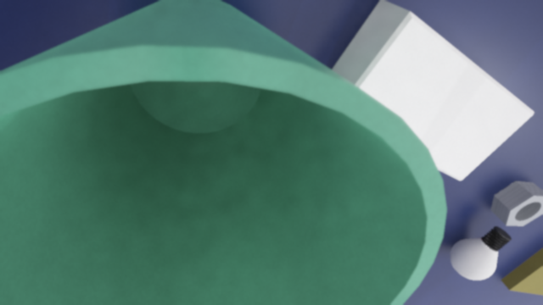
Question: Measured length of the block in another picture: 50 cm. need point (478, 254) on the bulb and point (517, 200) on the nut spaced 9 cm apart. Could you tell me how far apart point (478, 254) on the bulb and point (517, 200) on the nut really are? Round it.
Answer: They're about 4 cm apart.

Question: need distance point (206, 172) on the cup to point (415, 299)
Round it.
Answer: Around 24 cm, point to point.

